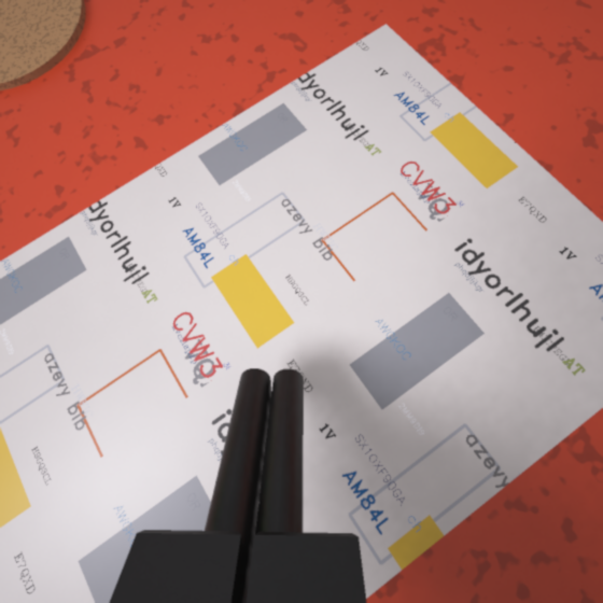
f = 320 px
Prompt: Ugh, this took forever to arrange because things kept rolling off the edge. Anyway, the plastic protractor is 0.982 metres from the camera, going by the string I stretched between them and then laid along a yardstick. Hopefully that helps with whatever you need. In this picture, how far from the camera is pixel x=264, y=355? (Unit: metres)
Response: 0.139 metres.

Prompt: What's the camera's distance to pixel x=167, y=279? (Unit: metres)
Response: 0.151 metres.

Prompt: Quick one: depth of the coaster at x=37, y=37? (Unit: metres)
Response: 0.191 metres.

